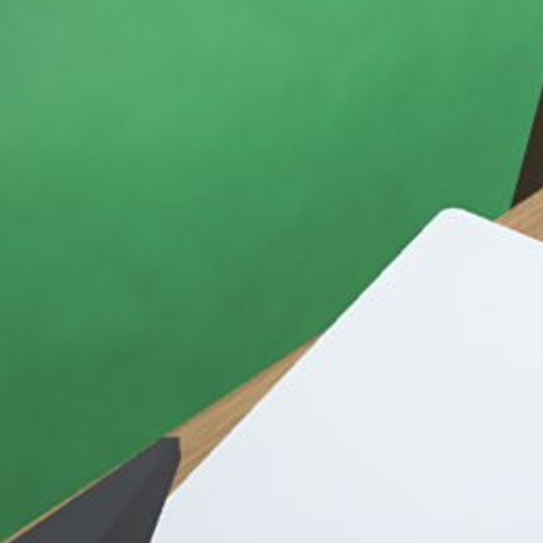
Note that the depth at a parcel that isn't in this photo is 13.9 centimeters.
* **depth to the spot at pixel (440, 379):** 43.3 centimeters
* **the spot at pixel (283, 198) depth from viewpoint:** 65 centimeters
